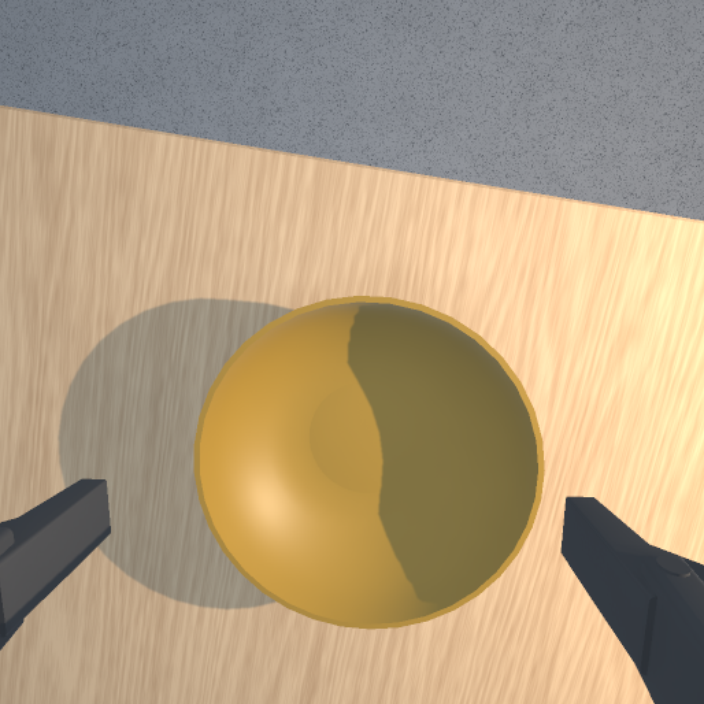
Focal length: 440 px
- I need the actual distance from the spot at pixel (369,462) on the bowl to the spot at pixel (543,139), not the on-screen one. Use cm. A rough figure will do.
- 91 centimetres or so.
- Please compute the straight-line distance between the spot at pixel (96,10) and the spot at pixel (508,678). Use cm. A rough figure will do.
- Estimated: 131 centimetres.
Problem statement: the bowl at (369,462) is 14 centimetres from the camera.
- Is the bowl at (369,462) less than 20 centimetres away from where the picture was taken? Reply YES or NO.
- YES.
